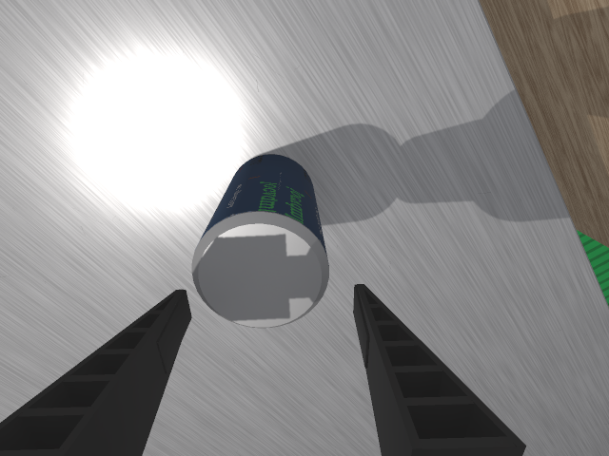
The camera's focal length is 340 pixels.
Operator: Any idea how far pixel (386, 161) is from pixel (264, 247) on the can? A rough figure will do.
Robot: around 0.15 m
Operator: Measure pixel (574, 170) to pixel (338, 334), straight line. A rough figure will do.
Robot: around 0.89 m
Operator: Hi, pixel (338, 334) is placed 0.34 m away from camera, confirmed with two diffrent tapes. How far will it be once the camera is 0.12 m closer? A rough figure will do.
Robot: 0.22 m
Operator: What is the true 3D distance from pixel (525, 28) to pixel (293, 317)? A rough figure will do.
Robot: around 0.86 m
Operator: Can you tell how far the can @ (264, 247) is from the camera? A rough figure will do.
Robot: around 0.16 m
